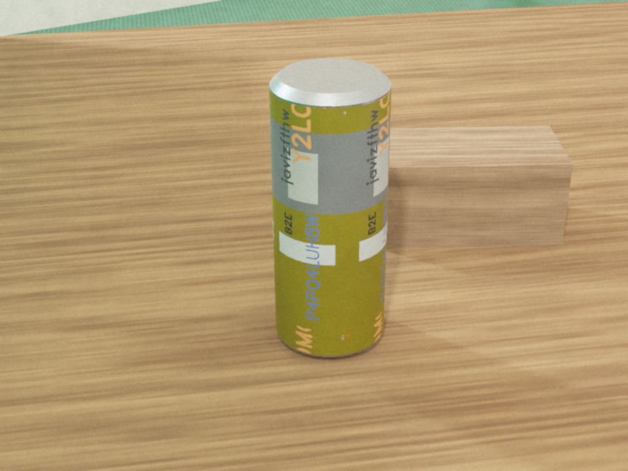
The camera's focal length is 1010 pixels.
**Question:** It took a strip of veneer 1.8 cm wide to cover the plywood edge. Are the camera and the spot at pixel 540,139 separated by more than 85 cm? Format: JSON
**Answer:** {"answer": false}

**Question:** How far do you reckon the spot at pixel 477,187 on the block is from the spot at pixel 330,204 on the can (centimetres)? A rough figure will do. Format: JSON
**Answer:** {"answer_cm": 15}

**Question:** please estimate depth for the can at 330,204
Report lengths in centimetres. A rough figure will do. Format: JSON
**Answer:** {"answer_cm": 44}

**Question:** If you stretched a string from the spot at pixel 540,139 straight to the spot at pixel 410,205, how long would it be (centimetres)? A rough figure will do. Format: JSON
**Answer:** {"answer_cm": 9}

